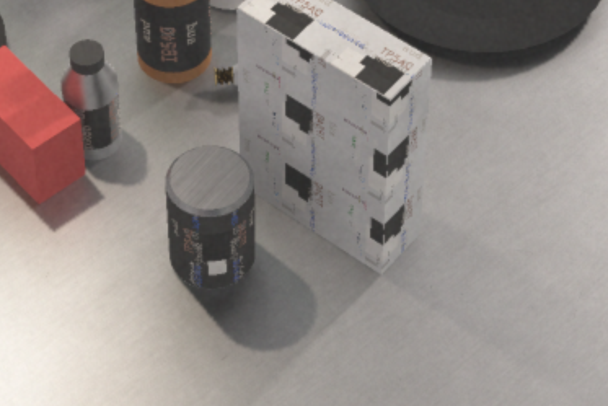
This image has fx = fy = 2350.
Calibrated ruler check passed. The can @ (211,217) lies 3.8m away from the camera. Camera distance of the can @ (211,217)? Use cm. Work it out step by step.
Distance from the camera = 380.0 cm (given)
Answer: 380.0 cm
